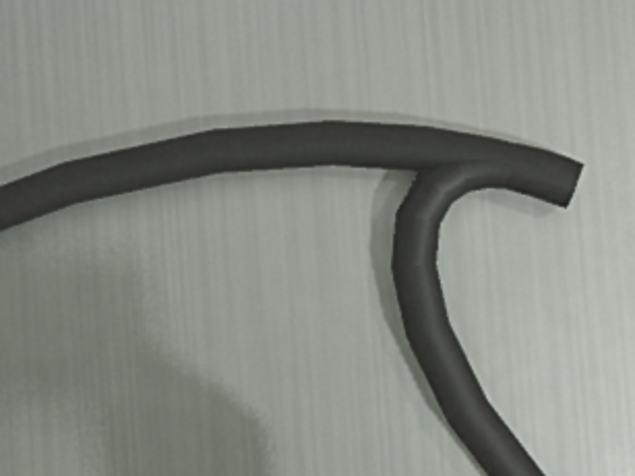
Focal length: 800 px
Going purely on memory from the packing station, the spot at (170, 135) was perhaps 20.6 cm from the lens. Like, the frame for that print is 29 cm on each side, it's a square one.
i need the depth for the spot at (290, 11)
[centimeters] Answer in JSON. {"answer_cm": 11.6}
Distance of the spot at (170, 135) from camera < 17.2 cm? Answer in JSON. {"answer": true}
